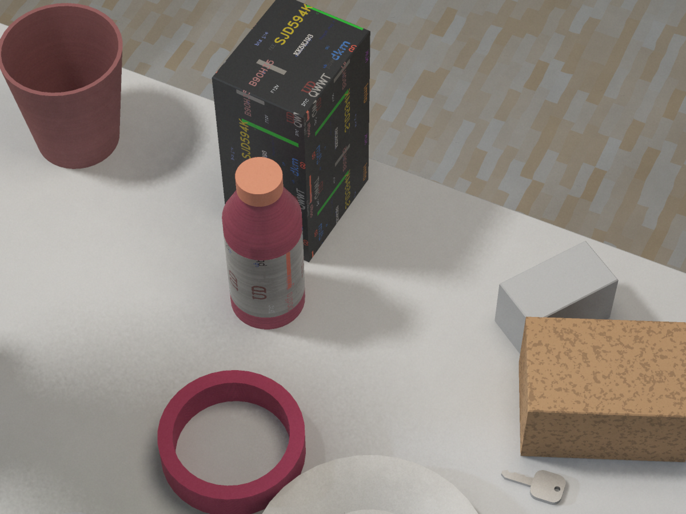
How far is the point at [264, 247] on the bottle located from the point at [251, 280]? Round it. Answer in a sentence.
Taking depth into account, the point at [264, 247] on the bottle and the point at [251, 280] are 0.04 m apart.
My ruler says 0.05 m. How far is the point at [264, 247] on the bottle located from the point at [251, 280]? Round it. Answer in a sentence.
Measured in 3D, the distance from the point at [264, 247] on the bottle to the point at [251, 280] is 0.05 m.
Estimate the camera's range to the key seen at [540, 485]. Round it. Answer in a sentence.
The depth at the key seen at [540, 485] is 1.33 m.
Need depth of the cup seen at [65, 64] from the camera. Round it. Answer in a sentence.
The depth of the cup seen at [65, 64] is 1.52 m.
